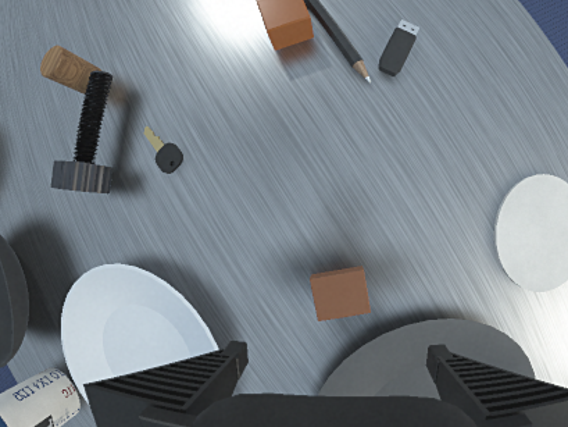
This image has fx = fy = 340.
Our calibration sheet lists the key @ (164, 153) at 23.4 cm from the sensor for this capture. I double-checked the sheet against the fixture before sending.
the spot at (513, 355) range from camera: 18.1 cm.
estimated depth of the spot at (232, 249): 22.9 cm.
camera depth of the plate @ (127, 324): 24.1 cm.
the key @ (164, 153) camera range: 23.4 cm.
